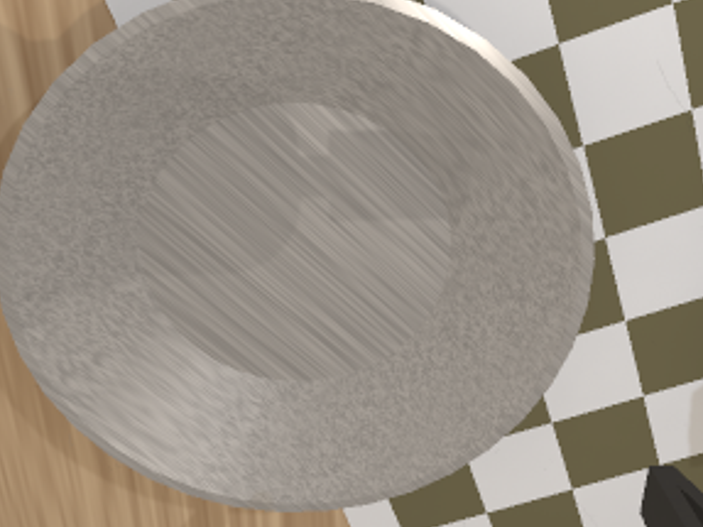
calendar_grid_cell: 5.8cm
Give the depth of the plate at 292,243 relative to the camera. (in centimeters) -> 22.5
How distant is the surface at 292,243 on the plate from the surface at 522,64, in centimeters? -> 7.2
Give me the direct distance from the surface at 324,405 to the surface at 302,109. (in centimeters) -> 8.5
